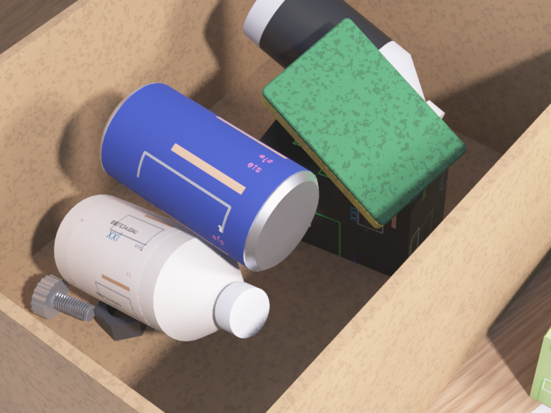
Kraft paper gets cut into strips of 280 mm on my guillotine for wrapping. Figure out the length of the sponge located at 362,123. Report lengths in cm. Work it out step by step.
Distance ≈ 67.3 cm
Edge pixels: (301, 55), (423, 190)
Apparent size = √((423 − 301)² + (190 − 55)²) = 182 px
Focal length ≈ 1090 px
Real size = distance × apparent size ÷ focal length = 67.3 × 182 ÷ 1090 = 11.2 cm
